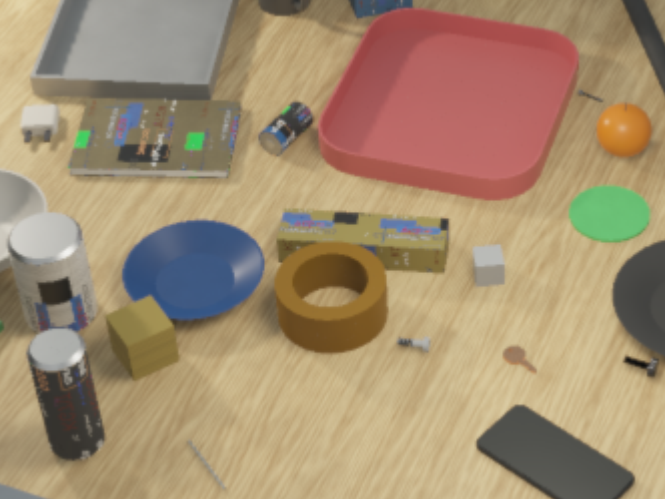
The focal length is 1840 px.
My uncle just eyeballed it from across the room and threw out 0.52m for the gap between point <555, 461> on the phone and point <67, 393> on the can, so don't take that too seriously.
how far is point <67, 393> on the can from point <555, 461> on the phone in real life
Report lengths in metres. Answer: The vector from point <555, 461> on the phone to point <67, 393> on the can has a length of 0.45m.
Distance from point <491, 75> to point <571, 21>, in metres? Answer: The 3D distance between point <571, 21> and point <491, 75> comes to 0.14m.
